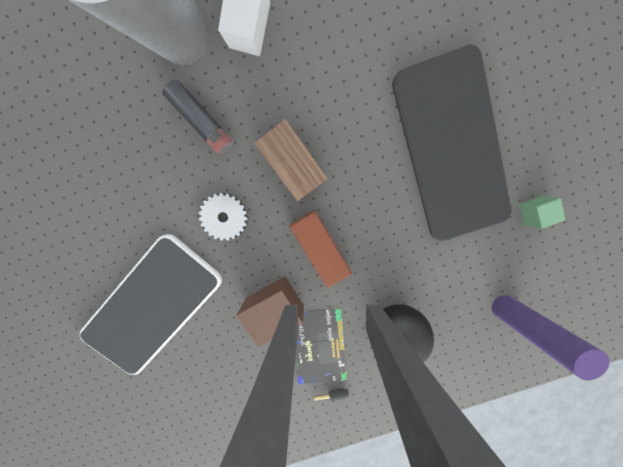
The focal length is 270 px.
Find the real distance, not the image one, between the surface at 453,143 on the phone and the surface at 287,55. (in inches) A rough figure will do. 6
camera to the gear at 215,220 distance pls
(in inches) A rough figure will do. 10
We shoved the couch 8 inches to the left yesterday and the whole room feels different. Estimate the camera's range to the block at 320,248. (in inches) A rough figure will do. 10
